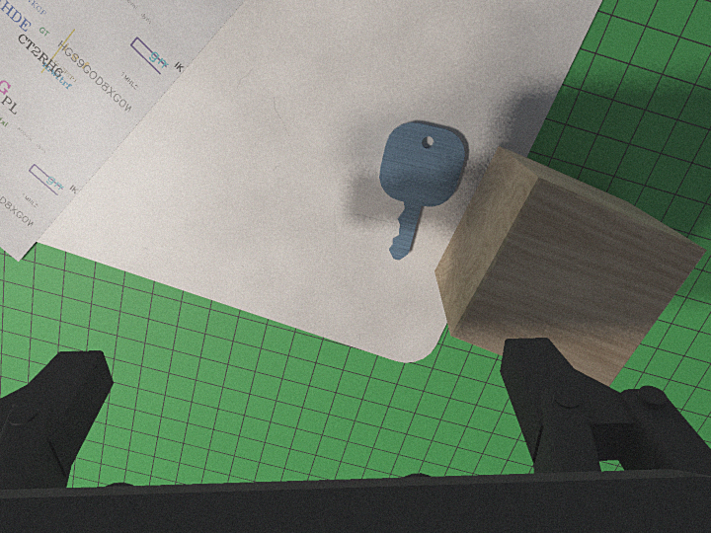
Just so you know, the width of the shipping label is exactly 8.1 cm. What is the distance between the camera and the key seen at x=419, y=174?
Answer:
18.2 cm.
